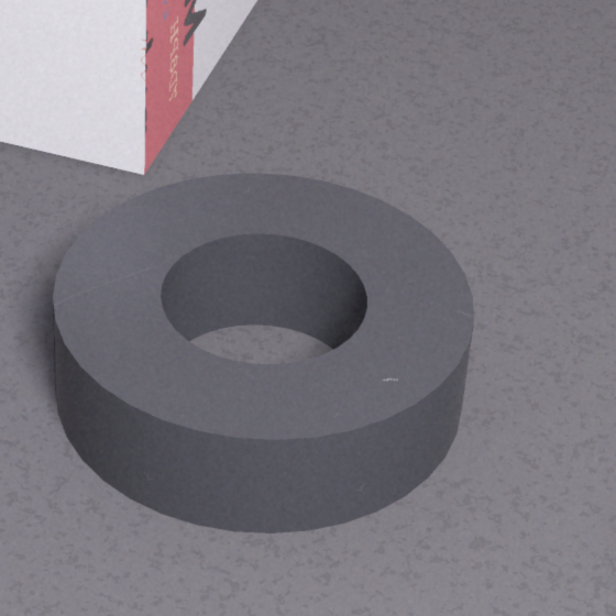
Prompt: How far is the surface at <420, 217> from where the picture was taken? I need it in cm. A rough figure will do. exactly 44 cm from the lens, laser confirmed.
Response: 44 cm.

